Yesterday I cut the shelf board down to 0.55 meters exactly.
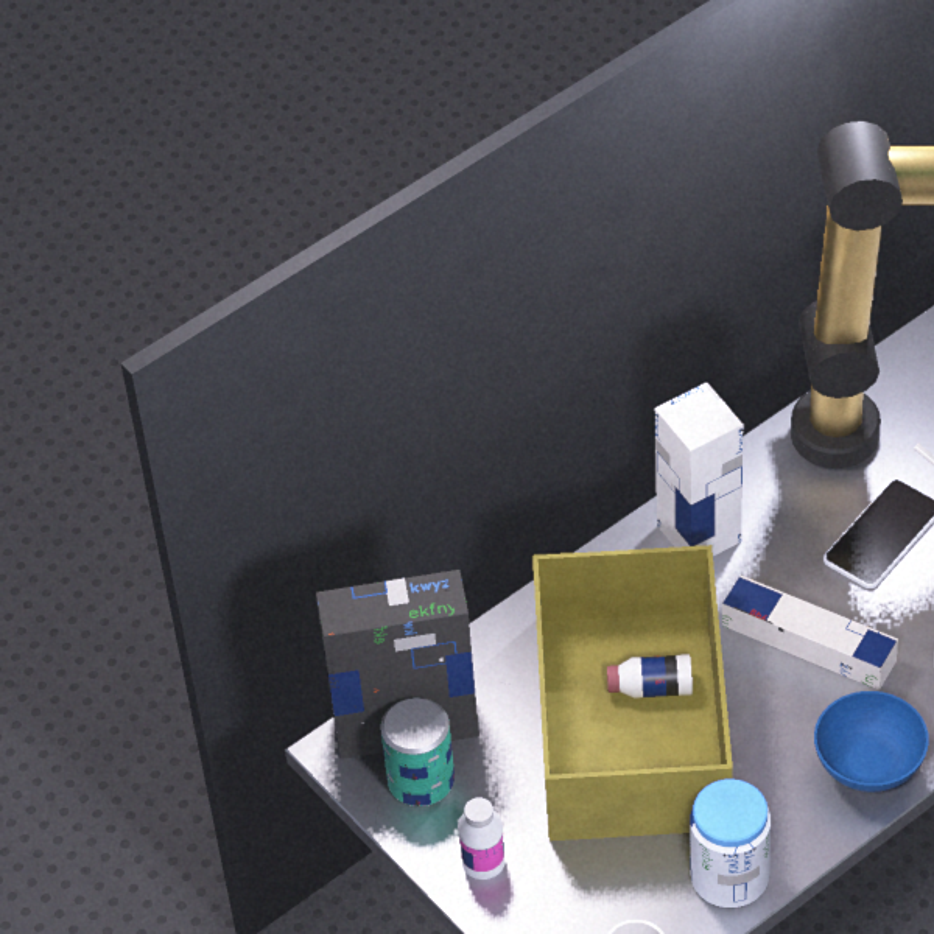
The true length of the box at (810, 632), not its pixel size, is 0.2 meters.
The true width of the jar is 0.08 meters.
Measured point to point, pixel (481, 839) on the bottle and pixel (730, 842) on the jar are 0.27 meters apart.
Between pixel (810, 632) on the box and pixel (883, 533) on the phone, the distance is 0.19 meters.
